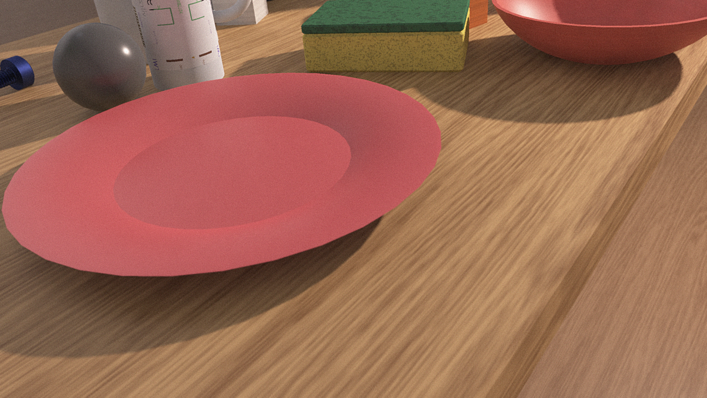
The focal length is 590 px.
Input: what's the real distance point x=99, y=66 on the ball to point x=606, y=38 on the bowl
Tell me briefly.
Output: approx 29.3 centimeters
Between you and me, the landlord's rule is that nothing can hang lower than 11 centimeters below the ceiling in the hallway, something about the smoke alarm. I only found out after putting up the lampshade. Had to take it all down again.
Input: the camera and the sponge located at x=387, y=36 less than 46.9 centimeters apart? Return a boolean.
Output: true
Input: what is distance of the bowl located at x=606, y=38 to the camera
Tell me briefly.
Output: 33.7 centimeters.
